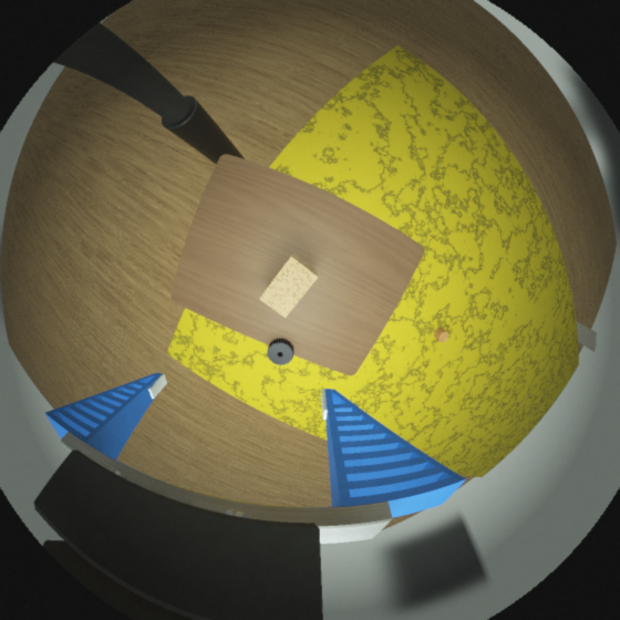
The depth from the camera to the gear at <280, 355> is 0.451 meters.
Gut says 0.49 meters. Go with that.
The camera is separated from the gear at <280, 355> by 0.451 meters.
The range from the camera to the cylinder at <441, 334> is 0.443 meters.
